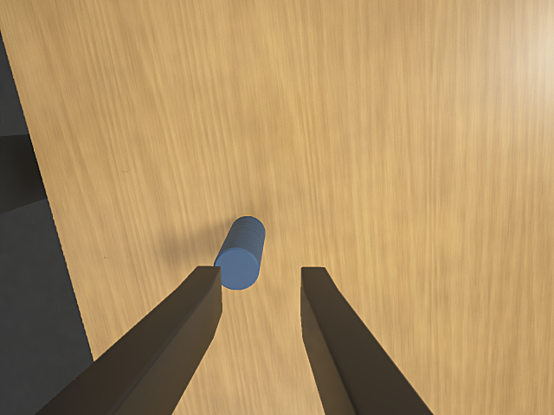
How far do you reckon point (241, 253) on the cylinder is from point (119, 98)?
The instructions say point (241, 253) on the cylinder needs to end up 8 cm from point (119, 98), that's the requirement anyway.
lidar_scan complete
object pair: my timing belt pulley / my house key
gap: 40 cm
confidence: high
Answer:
about 16 cm
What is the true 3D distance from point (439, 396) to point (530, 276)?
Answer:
about 14 cm
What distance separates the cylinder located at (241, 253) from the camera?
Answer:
about 22 cm
